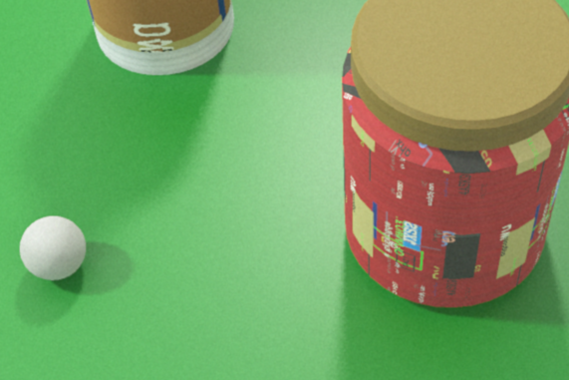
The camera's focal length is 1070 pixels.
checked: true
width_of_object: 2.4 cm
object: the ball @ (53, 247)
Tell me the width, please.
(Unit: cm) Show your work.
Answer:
True size ≈ 2.4 cm (given)
No estimate is needed, so the answer is 2.4 cm.
